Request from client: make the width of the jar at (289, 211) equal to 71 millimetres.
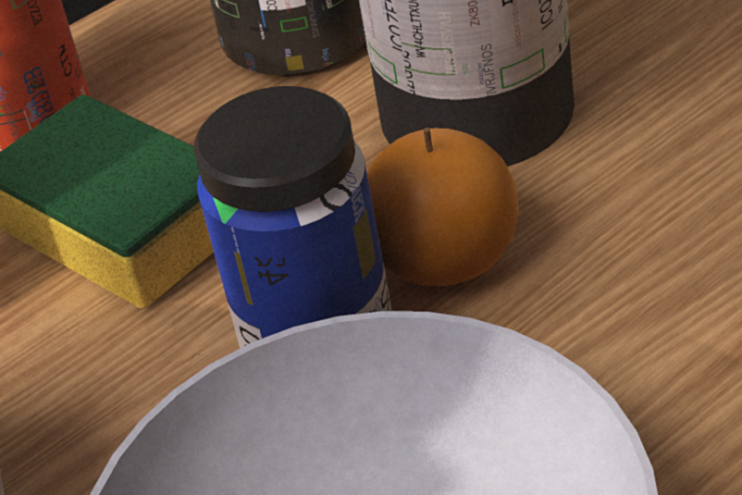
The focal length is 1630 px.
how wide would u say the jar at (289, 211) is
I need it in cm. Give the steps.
Depth ~ 58.0 cm
Opposite edges: (207, 229), (369, 189)
Apparent size = sqrt((369 - 207)**2 + (229 - 189)**2) = 167 px
Real size = depth * apparent size / focal length = 58.0 * 167 / 1630 = 5.9 cm
